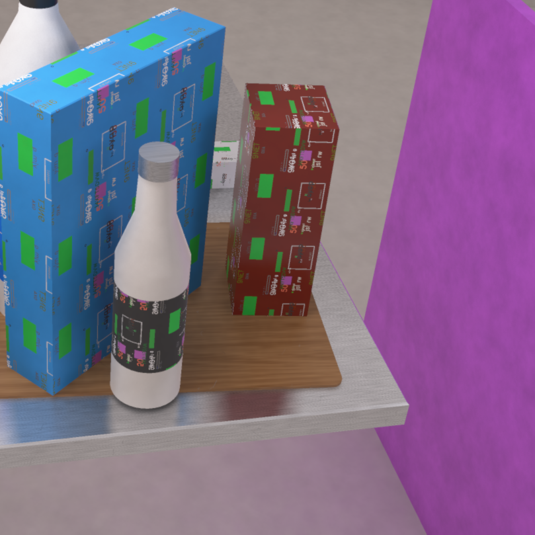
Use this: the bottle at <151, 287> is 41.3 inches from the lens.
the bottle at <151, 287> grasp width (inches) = 2.9
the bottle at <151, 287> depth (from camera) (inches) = 41.3
